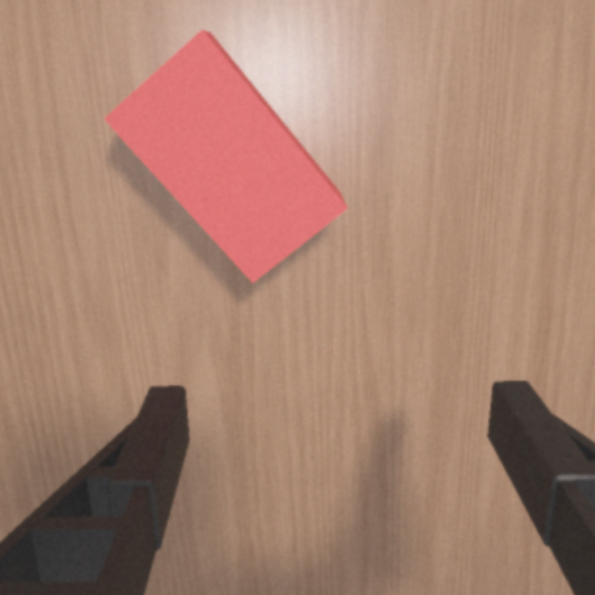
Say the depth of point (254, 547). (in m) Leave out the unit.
0.24
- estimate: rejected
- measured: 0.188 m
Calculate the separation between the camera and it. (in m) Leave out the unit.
0.188
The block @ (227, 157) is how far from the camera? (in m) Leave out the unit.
0.124
